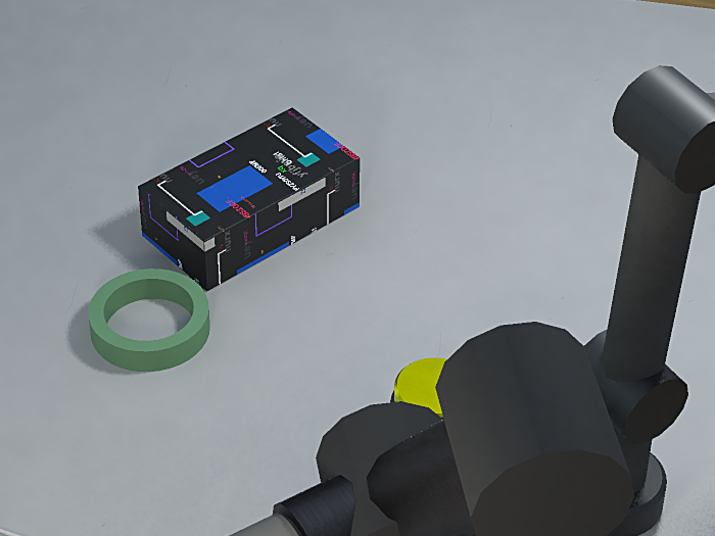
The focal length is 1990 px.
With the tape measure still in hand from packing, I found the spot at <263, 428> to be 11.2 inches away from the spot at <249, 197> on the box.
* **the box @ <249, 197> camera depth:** 86 inches
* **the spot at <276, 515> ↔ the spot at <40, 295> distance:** 29.2 inches
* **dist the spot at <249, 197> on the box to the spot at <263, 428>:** 11.2 inches
